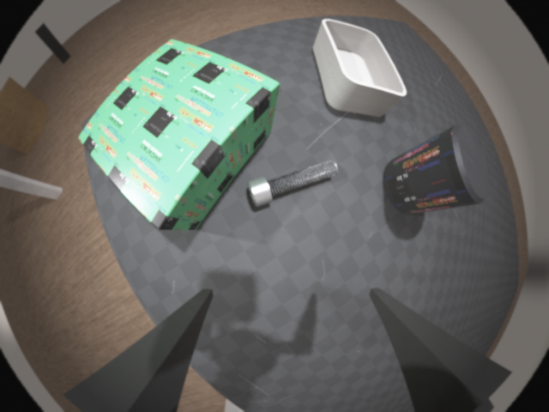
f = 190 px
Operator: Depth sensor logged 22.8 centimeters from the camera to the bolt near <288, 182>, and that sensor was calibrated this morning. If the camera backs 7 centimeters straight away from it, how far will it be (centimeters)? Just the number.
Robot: 29.8
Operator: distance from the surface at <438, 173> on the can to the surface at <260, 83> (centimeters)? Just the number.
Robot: 21.3
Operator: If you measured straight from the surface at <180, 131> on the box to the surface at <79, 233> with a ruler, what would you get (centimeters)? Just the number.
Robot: 182.6
